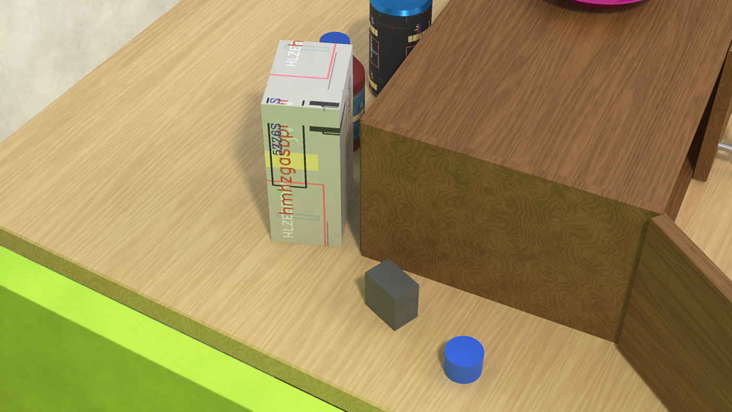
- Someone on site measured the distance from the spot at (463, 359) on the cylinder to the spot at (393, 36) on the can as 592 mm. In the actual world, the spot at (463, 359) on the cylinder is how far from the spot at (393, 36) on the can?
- 592 mm
